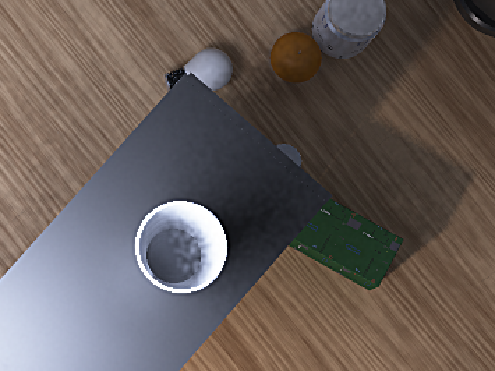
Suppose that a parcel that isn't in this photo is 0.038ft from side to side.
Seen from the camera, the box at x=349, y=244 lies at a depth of 8ft.
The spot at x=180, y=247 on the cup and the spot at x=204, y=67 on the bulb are 2ft apart.
